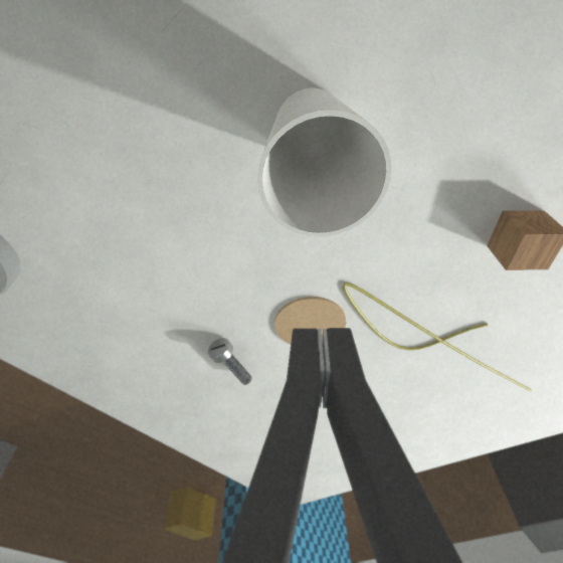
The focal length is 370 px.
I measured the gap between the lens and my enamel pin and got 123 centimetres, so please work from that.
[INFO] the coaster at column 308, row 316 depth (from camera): 43.1 centimetres
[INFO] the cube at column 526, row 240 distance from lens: 32.4 centimetres
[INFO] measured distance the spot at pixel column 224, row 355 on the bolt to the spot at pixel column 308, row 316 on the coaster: 11 centimetres
